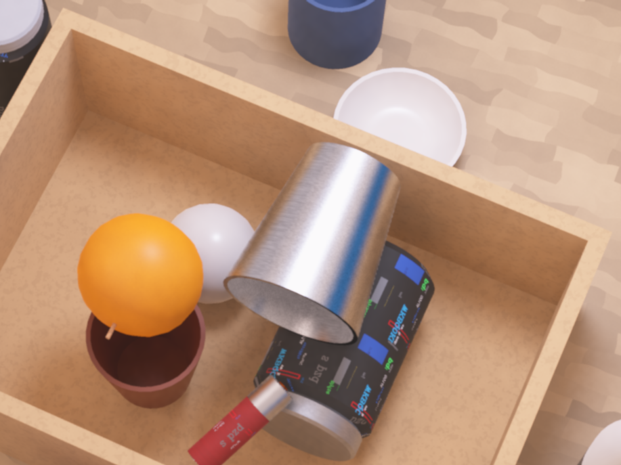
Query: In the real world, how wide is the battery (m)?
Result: 0.021
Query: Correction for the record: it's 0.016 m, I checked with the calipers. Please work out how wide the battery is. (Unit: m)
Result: 0.016
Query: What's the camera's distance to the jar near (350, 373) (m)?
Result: 0.814
